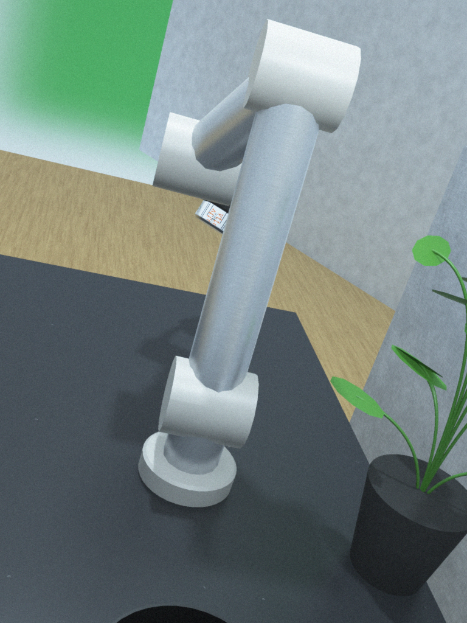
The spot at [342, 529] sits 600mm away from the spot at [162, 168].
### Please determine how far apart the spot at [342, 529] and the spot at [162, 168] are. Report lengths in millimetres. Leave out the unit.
600

